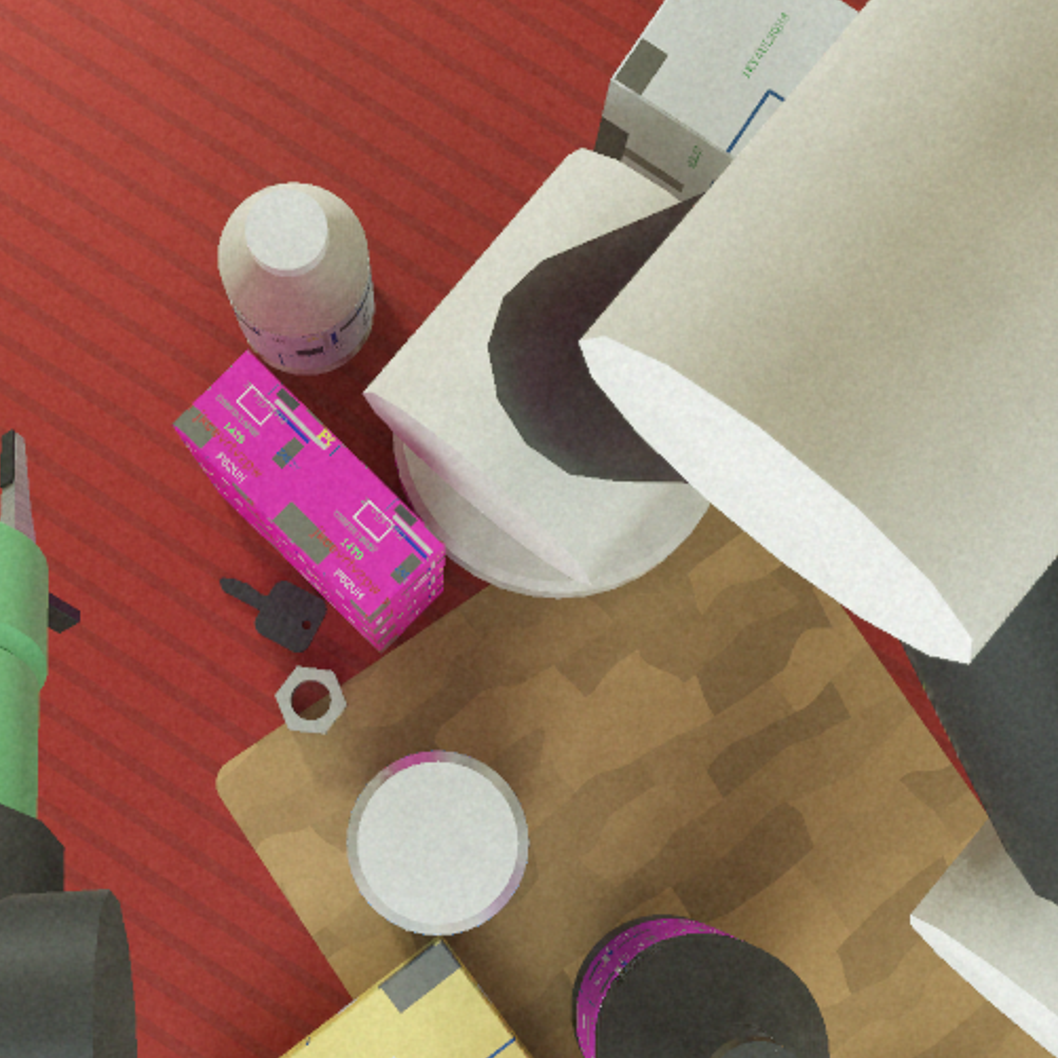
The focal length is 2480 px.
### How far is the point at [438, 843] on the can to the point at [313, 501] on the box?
approximately 5.5 in

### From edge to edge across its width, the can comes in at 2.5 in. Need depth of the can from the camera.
approximately 34.3 in

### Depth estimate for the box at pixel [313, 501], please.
approximately 32.4 in

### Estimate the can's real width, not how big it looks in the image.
2.5 in

